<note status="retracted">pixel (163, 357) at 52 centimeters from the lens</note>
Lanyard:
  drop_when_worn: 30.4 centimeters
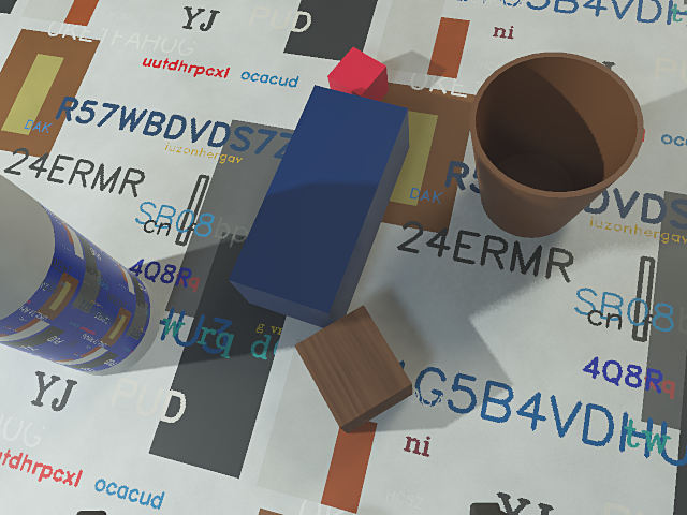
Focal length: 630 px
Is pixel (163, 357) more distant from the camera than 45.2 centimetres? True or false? False.
